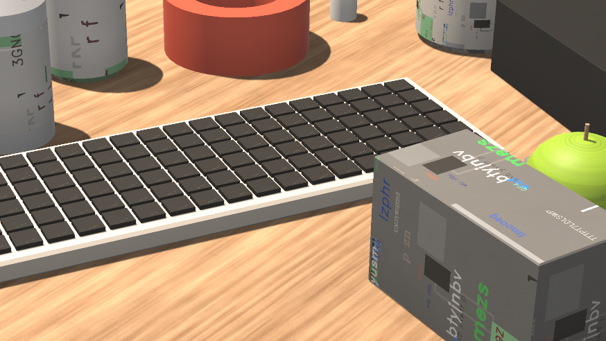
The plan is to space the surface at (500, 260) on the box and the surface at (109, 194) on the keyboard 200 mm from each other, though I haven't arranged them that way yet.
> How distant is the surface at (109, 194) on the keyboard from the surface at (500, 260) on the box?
269 mm
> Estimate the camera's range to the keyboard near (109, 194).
829 mm
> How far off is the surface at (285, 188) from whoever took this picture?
840 mm
